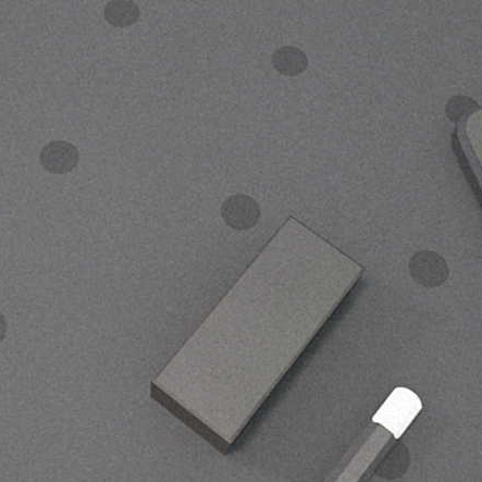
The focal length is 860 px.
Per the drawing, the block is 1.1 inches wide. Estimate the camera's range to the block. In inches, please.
9.6
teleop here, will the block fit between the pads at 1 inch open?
No.
